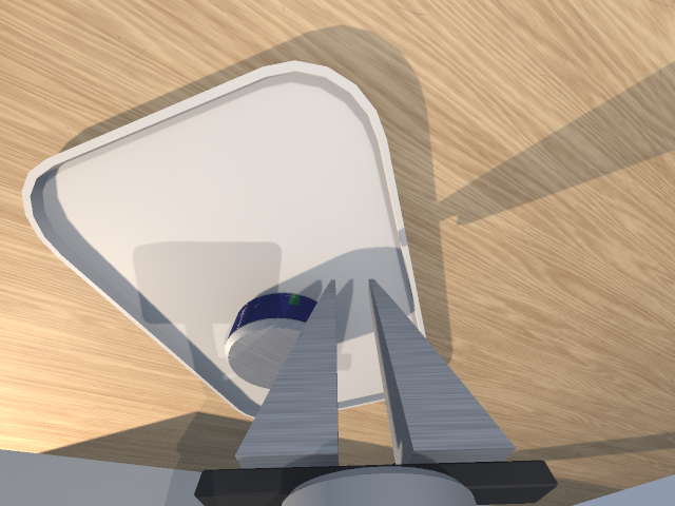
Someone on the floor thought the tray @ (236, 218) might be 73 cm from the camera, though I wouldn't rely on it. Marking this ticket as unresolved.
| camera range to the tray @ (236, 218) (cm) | 15.7 |
